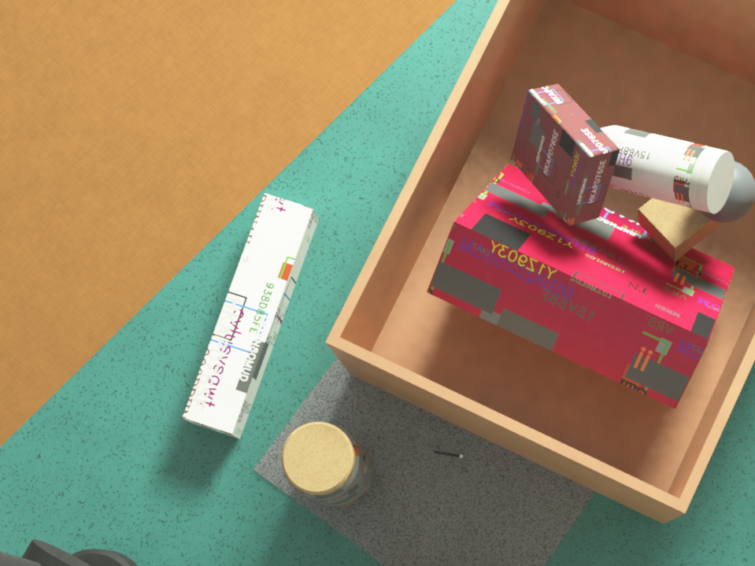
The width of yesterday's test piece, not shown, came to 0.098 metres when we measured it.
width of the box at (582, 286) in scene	0.21 metres
